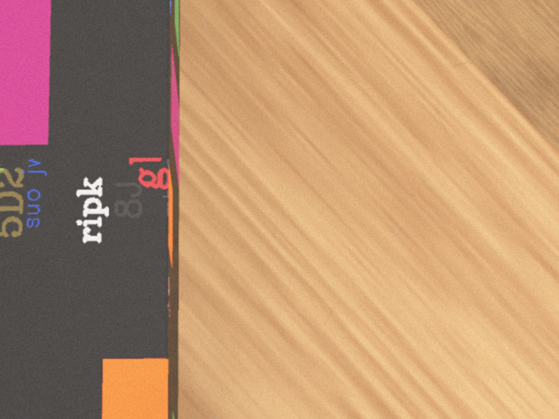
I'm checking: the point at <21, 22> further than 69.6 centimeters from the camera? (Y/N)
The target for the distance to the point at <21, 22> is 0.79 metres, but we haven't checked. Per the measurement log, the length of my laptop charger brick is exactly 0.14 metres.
Y
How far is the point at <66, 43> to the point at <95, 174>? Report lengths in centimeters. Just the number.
4.2
